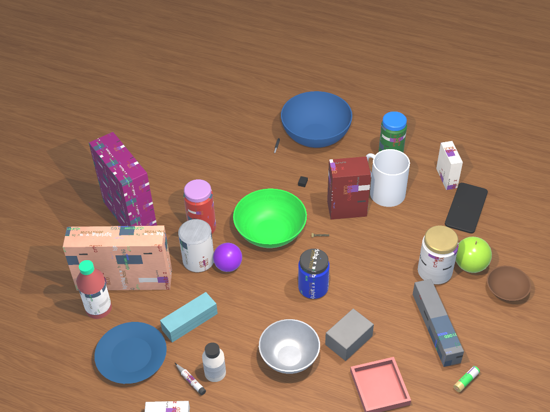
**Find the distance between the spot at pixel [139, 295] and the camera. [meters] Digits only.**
1.94

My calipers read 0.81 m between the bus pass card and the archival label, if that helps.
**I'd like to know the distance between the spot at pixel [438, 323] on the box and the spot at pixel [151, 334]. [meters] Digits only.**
0.61

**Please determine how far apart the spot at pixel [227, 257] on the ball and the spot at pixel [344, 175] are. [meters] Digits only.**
0.33

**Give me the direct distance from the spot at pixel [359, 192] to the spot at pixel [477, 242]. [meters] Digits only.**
0.3

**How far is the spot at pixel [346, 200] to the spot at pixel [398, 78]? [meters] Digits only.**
0.56

